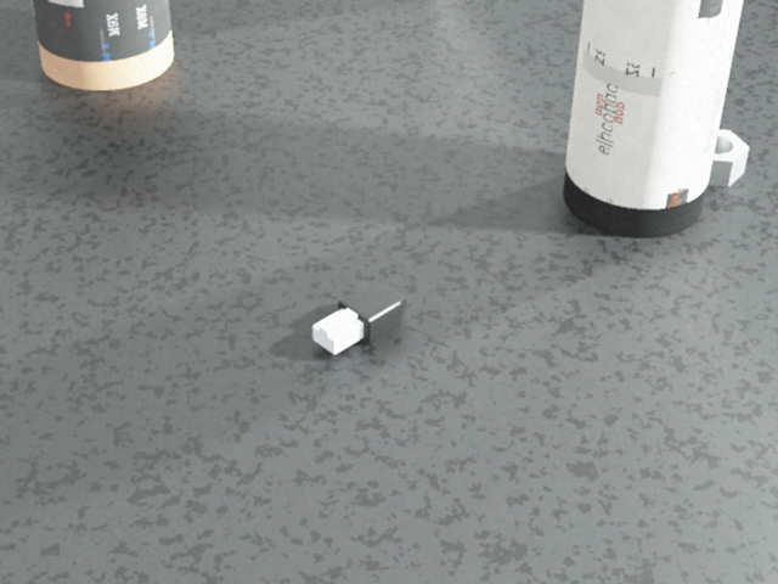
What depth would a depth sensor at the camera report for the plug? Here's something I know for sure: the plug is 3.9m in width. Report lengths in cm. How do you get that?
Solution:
3.9m can't be right, so I'll go by the picture.
Physical size ≈ 2.0 cm
Edges: (346, 296), (372, 340)
Apparent size = √((372 − 346)² + (340 − 296)²) = 51 px
Focal length ≈ 1360 px
Distance = focal length × physical size ÷ apparent size = 1360 × 2.0 ÷ 51 = 53.3 cm
